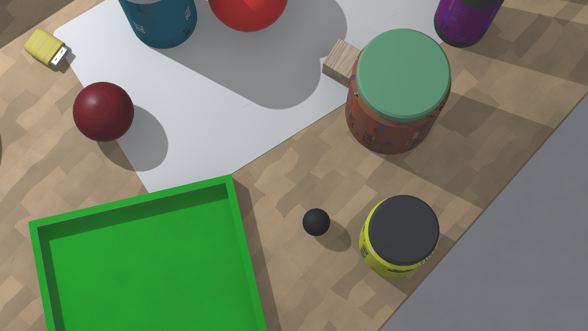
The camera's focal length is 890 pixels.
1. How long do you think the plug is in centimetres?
3.9 cm
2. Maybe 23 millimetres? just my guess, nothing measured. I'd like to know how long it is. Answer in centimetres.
3.9 cm
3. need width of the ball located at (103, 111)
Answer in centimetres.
5.5 cm
